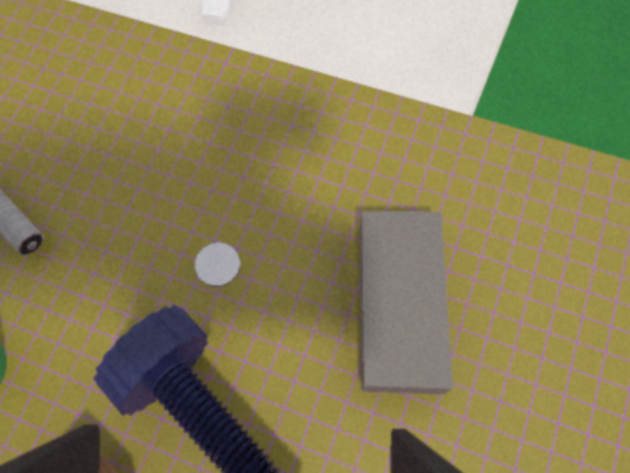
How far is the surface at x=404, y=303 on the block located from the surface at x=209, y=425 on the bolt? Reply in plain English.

Just about 9.8cm.

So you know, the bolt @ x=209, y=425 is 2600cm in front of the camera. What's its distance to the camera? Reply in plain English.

2600cm can't be right. It looks like about 25cm.

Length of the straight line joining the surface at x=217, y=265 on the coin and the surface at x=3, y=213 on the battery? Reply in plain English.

It comes to 11.1cm.

